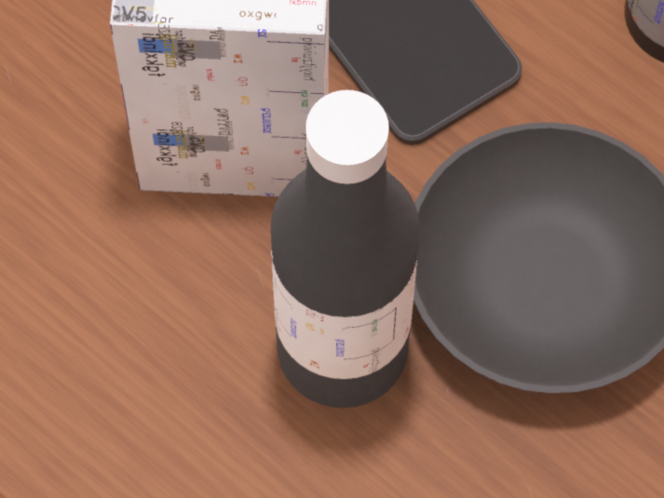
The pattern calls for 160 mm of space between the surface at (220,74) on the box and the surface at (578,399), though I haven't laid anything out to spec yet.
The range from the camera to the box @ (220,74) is 984 mm.
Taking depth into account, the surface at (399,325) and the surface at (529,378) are 84 mm apart.
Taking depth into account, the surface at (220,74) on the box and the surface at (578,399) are 226 mm apart.
